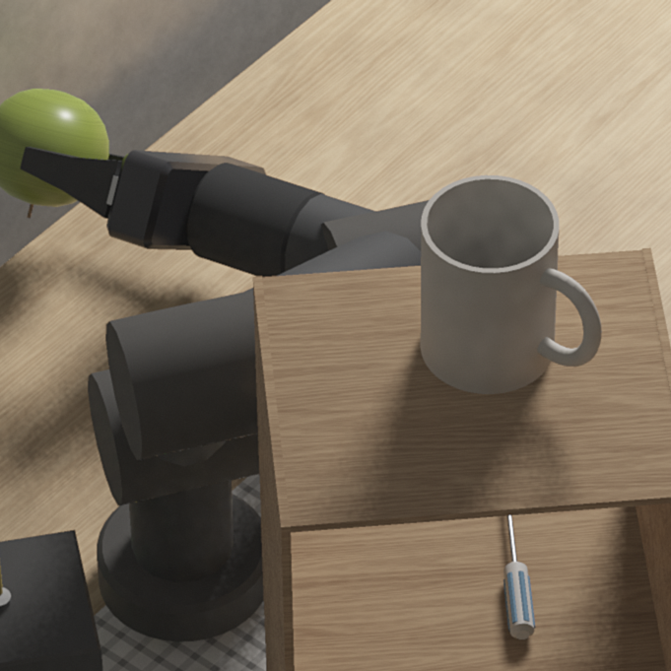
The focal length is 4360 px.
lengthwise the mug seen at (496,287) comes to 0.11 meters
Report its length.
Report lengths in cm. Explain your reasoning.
Real size: about 11.0 cm (as stated)
No estimate is needed, so the answer is 11.0 cm.
